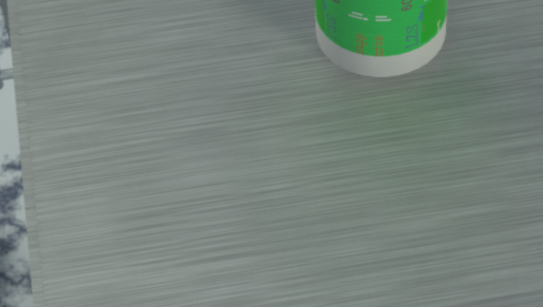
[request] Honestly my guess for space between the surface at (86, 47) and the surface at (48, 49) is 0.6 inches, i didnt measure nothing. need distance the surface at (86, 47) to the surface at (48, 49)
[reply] 0.8 inches
